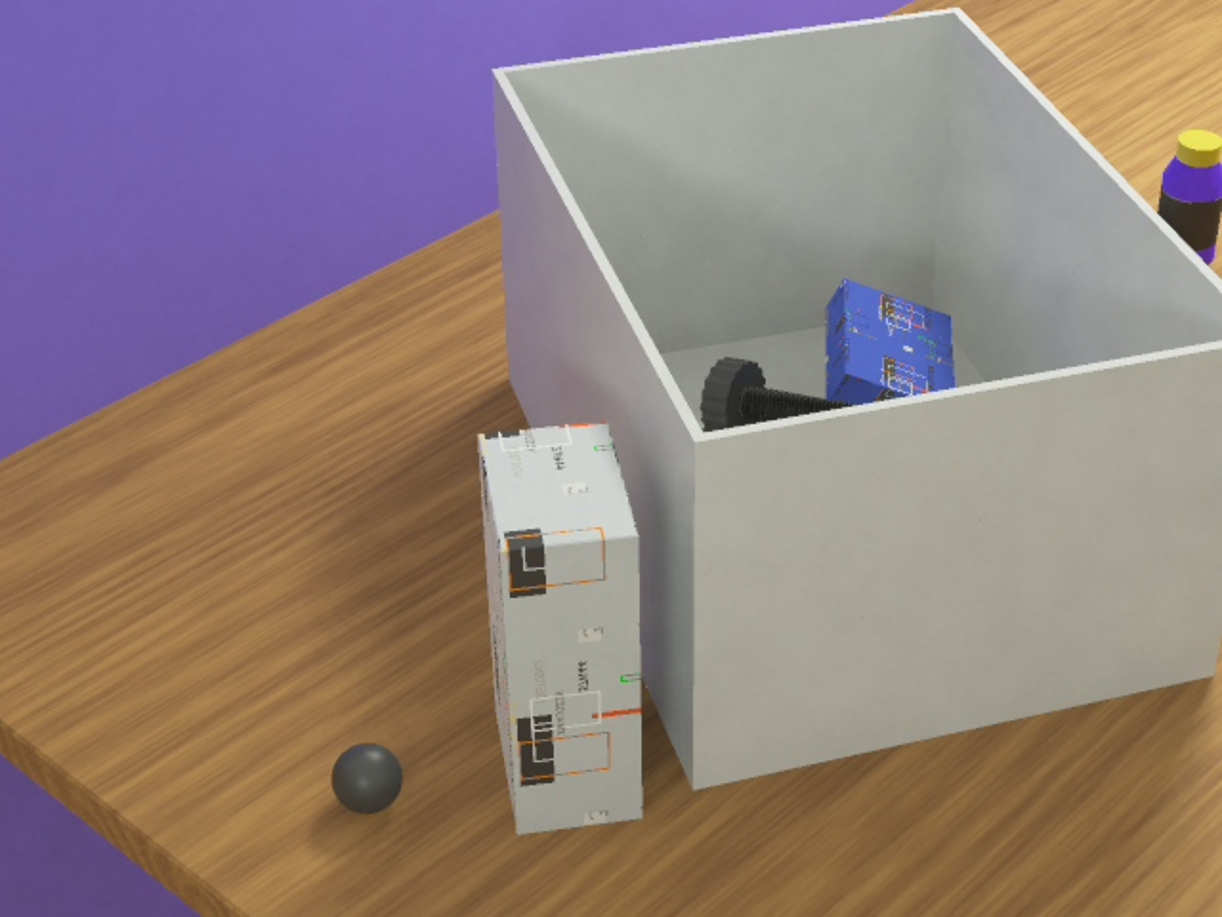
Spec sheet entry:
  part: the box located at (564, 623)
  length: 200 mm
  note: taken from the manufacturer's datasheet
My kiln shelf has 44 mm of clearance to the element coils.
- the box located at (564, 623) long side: 200 mm
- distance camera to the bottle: 1523 mm
